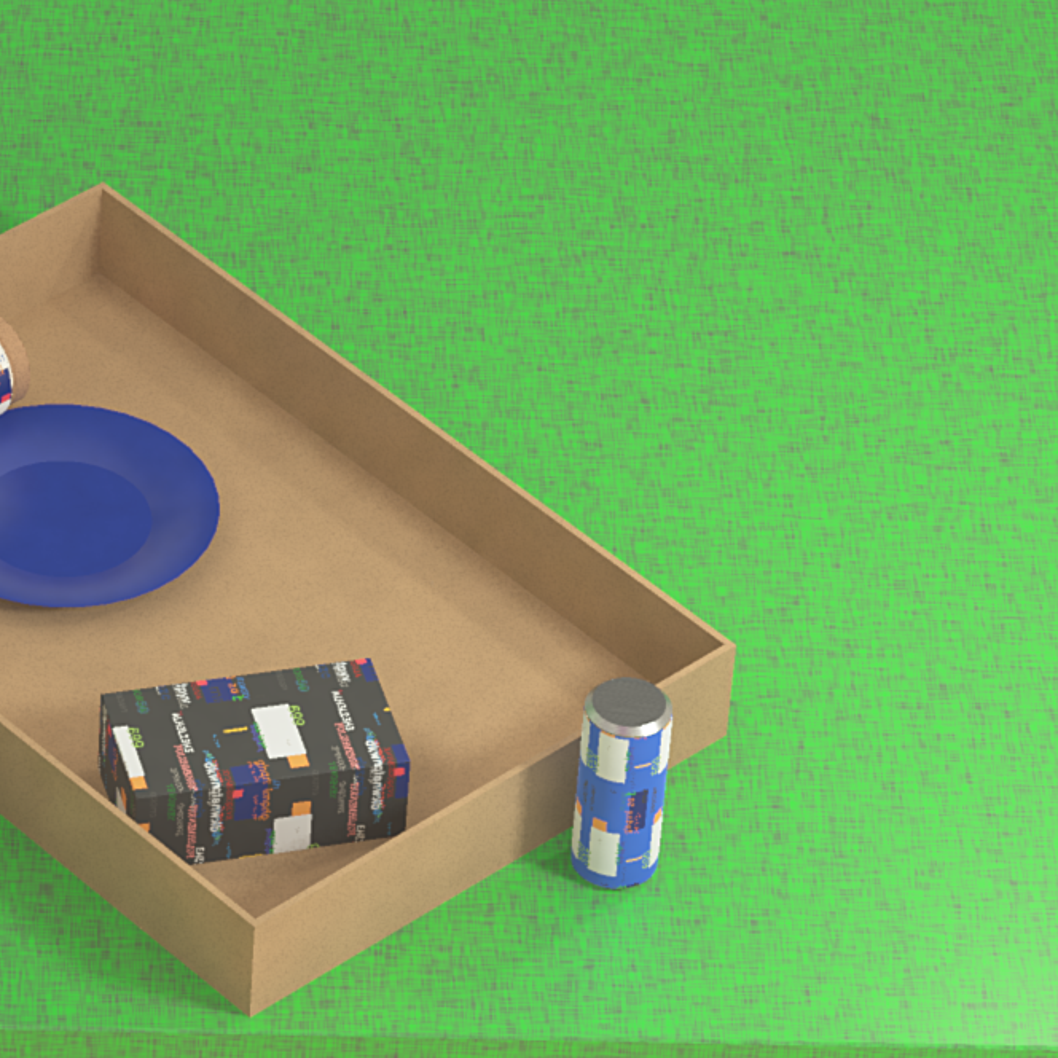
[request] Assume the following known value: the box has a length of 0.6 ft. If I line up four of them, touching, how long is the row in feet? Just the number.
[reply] 2.4
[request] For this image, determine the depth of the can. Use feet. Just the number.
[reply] 14.7
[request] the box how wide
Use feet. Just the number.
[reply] 0.4
